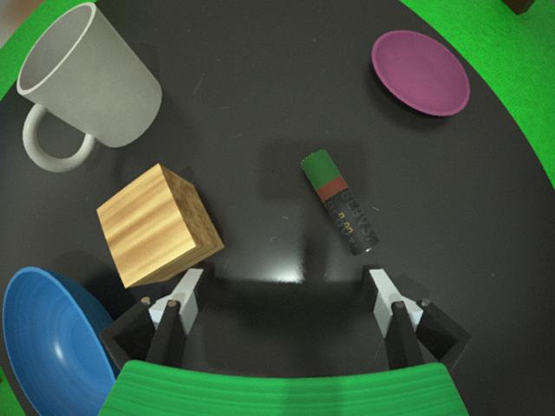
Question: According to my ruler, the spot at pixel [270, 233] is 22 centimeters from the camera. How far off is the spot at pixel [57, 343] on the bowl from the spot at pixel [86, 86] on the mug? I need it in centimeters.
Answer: 29

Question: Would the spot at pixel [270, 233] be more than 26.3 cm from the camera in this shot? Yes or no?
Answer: no

